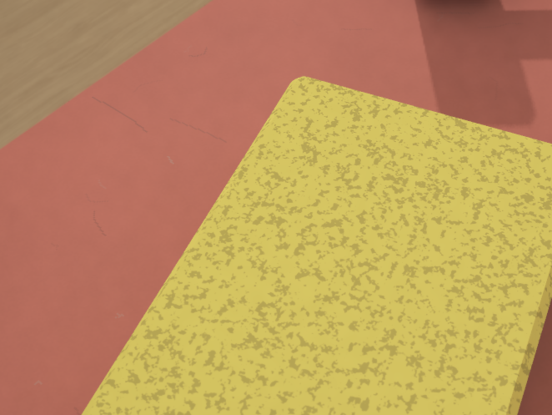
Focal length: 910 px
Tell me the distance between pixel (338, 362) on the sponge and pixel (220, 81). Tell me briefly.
roughly 12.1 cm
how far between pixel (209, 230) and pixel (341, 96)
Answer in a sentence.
They're about 5.2 cm apart.
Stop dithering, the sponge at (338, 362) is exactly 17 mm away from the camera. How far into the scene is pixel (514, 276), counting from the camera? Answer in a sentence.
Pixel (514, 276) sits about 18.4 cm away.
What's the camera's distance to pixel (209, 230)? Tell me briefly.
Approximately 19.3 cm.
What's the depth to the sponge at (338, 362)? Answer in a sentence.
It looks closer to 17.1 cm, so I'd double-check that 17 mm.
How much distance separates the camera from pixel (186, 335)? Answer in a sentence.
It's 17.6 cm away.
